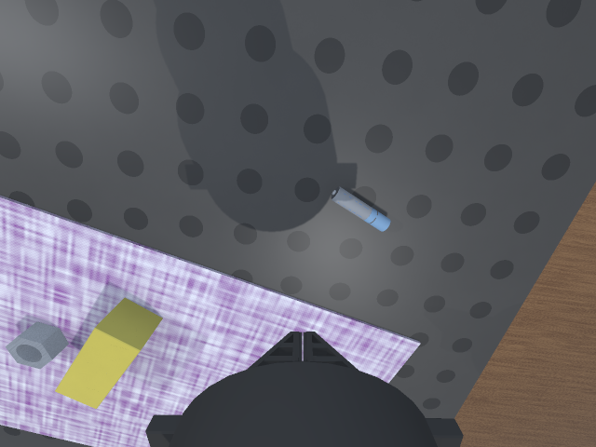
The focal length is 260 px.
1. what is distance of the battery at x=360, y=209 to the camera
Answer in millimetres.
Its depth is about 172 millimetres.
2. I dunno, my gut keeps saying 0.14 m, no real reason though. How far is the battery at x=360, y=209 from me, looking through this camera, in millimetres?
Its depth is about 172 millimetres.
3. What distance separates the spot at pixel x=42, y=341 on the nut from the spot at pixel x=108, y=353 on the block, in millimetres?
Just about 74 millimetres.
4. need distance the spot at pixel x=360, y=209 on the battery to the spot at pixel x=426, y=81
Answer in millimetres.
Roughly 85 millimetres.
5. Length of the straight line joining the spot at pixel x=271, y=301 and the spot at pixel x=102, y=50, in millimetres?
Looks like 198 millimetres.
